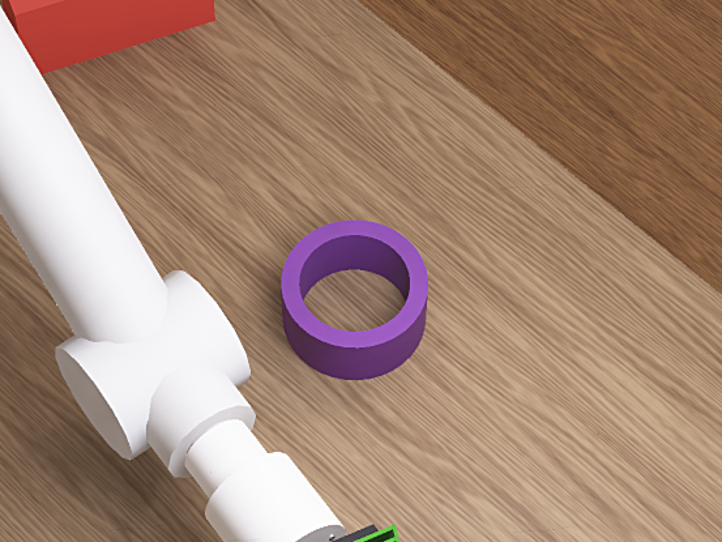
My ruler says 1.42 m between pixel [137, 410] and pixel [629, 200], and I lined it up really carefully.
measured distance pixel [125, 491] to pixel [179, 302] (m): 0.16
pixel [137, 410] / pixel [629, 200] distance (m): 1.42
